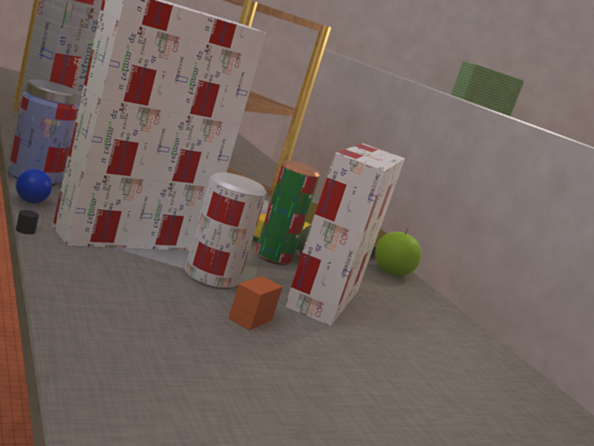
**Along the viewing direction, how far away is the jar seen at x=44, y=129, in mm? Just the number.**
917

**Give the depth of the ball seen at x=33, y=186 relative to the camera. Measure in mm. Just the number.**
853

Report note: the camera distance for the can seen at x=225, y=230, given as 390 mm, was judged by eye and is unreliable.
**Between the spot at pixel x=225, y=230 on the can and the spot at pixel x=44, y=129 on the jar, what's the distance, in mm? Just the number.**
321

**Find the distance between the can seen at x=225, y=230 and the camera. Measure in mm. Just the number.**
771

